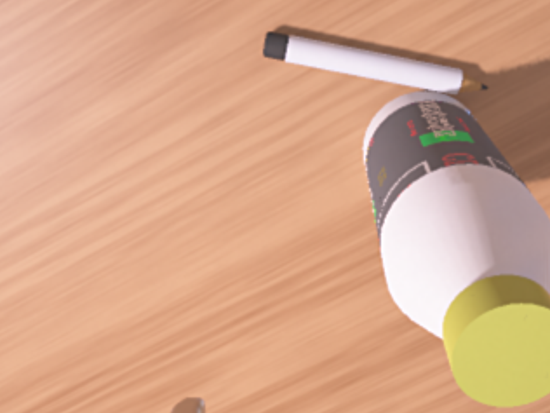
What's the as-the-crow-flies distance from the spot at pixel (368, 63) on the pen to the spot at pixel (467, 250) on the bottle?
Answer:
11.6 centimeters
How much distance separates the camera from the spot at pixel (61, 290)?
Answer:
32.5 centimeters
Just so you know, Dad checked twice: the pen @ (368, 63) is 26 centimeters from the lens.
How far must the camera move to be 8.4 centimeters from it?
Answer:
17.6 centimeters
